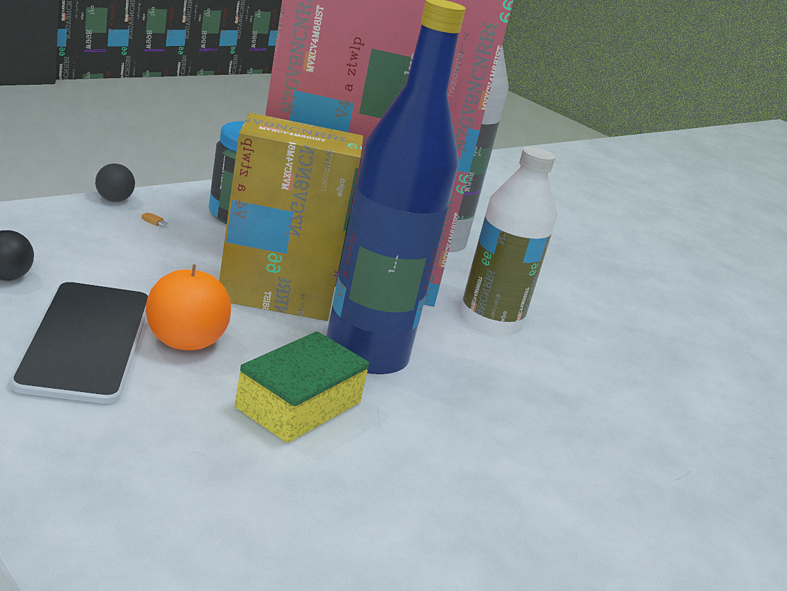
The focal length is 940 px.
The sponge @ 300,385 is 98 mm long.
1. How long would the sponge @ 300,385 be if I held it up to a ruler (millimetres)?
98 mm.
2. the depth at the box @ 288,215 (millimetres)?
811 mm from the camera.
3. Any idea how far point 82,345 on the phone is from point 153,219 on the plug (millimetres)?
254 mm
